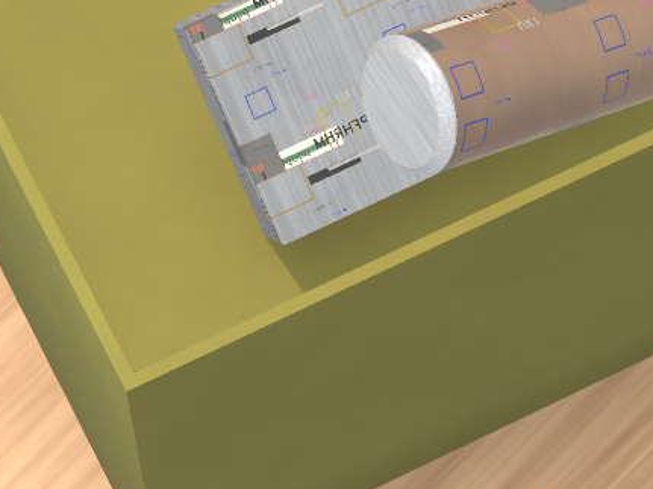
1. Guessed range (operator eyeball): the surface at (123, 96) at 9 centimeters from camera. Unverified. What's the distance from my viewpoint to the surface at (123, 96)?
The z-distance from the camera to the surface at (123, 96) is 166 centimeters.
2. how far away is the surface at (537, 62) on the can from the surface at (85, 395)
Measured point to point, the surface at (537, 62) on the can and the surface at (85, 395) are 20 centimeters apart.
